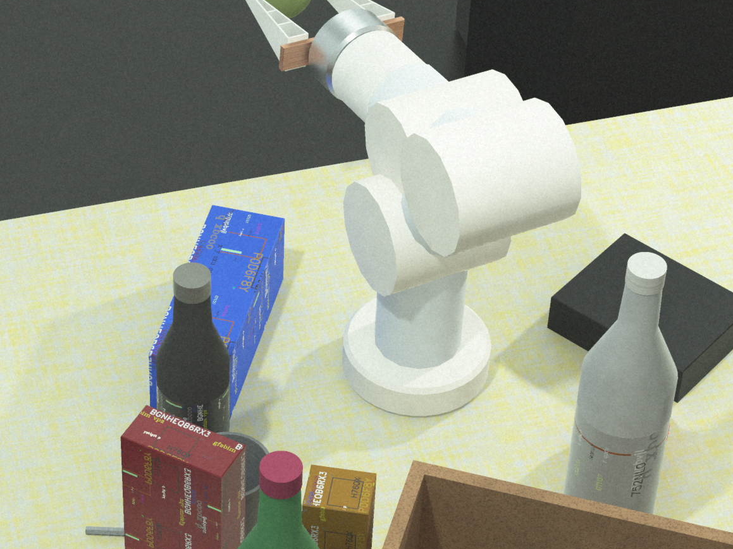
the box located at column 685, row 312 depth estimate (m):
2.2
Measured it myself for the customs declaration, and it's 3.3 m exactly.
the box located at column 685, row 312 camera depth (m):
3.3
